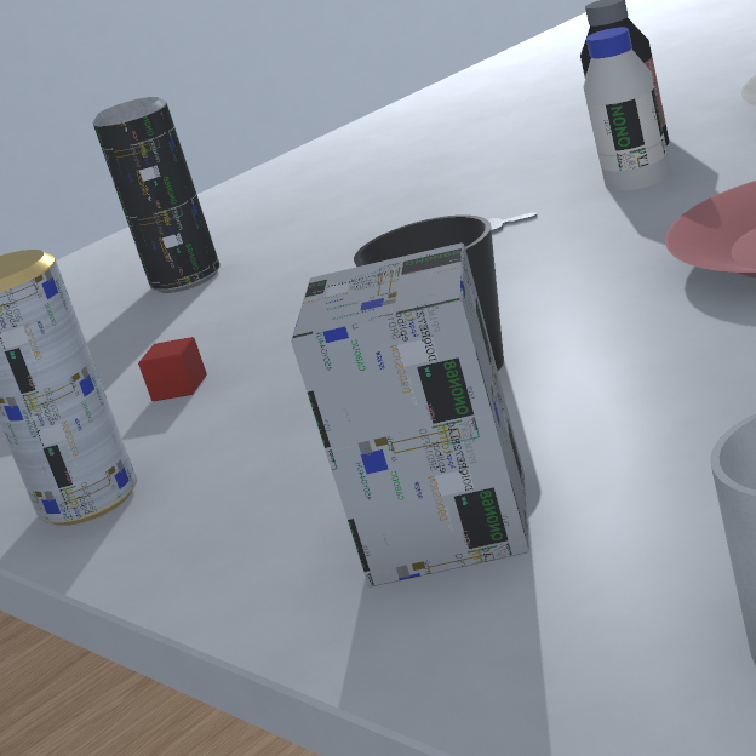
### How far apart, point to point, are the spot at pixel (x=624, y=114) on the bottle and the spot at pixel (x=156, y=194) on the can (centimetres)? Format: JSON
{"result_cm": 33.2}

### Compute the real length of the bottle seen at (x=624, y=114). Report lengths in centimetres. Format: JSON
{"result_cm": 11.2}

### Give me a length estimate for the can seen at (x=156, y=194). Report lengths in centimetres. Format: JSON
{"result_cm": 13.9}

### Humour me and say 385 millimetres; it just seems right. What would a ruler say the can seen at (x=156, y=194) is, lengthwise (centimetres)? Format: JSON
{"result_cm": 13.9}

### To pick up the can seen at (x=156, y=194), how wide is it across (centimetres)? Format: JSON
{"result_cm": 5.1}

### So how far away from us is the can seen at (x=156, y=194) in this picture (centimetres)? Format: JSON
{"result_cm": 105.1}

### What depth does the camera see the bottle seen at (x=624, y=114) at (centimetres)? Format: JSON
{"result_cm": 103.2}

